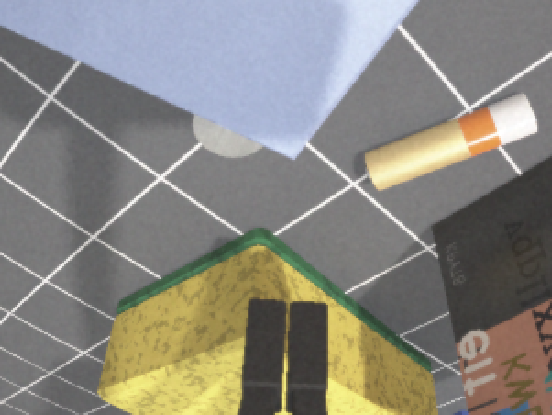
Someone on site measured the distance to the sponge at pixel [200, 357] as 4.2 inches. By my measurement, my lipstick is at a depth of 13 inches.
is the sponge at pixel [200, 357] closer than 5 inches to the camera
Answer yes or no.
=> Yes.
